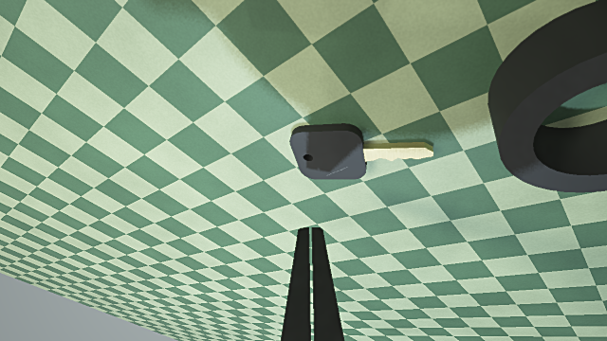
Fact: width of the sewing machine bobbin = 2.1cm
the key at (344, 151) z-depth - 12.3cm
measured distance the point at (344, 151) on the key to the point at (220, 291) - 23.1cm
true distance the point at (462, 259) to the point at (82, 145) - 19.9cm
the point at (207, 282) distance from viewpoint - 28.9cm
